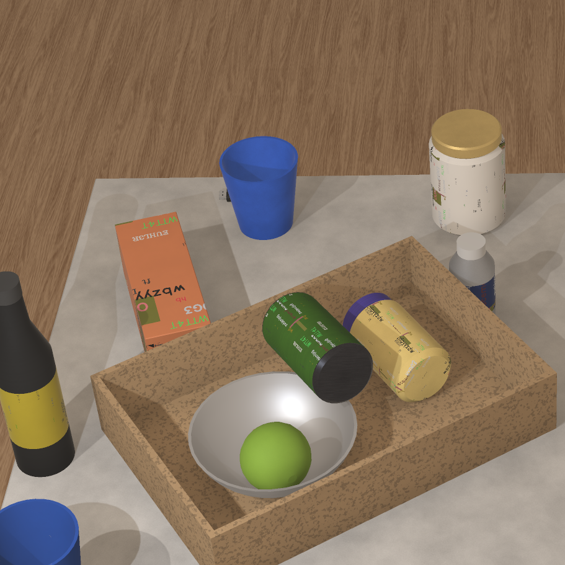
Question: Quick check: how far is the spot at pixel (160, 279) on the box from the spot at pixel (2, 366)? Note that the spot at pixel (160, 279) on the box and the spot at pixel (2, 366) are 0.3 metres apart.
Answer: 0.3 metres.

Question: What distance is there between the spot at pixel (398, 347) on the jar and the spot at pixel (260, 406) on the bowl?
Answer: 0.18 metres.

